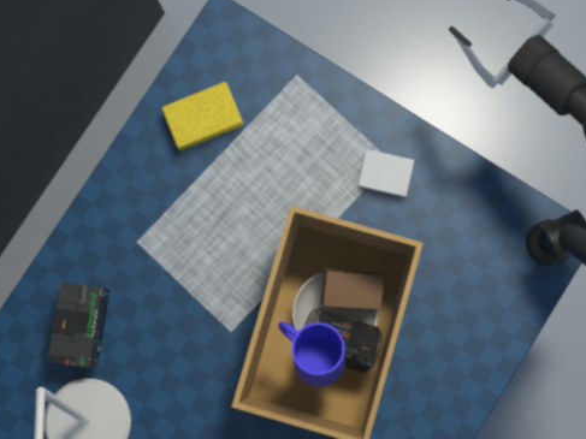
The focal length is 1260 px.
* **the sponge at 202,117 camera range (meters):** 2.04
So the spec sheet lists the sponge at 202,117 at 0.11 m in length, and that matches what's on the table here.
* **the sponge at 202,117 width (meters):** 0.08
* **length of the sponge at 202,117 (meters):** 0.11
